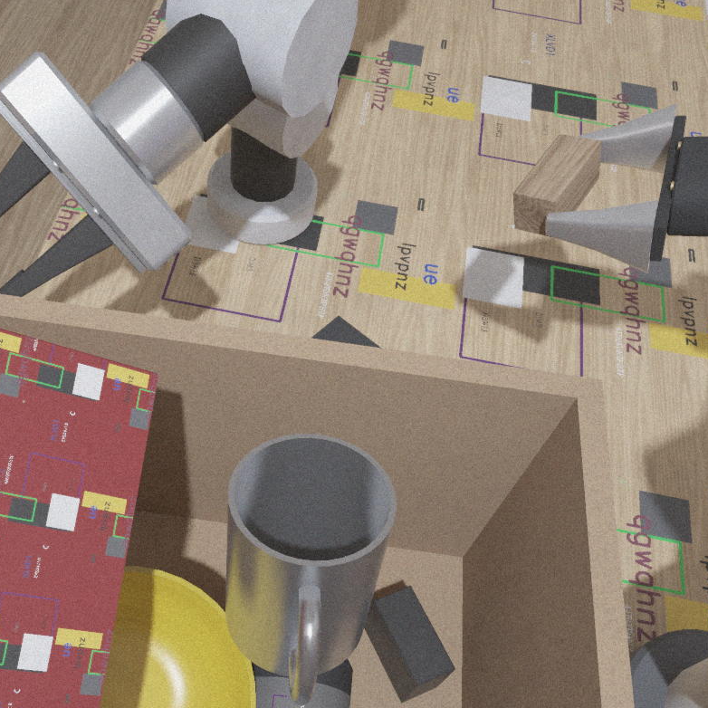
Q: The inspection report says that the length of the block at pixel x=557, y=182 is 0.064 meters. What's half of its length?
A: That would be 0.032 meters.
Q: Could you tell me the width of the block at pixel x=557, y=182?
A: 0.036 meters
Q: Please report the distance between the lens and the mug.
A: 0.453 meters.
